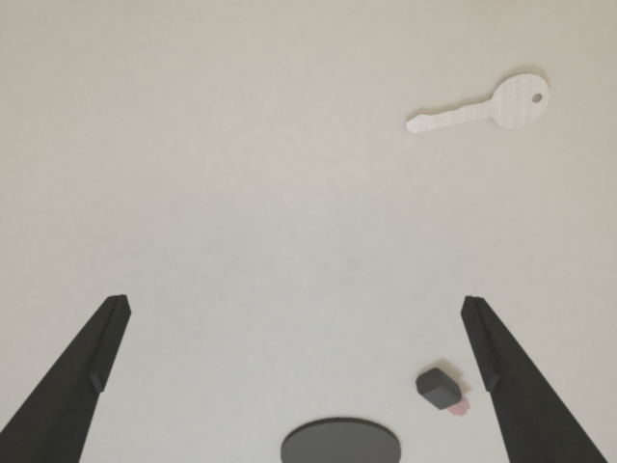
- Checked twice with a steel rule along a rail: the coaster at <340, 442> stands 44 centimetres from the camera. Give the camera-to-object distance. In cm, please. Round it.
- Depth: 44 centimetres.
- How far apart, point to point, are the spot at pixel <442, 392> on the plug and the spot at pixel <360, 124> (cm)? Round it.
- I get 22 centimetres.
